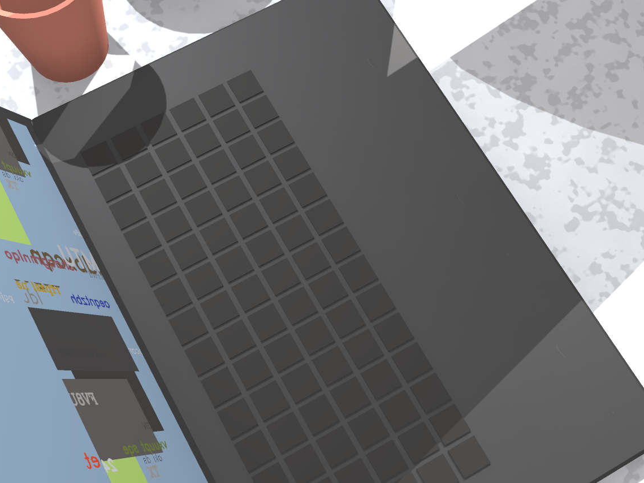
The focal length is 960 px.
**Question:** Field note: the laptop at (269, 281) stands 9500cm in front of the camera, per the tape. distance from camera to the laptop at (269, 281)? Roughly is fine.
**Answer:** It looks closer to 53cm, so I'd double-check that 9500cm.

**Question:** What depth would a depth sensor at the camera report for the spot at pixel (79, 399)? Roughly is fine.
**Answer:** 42cm.

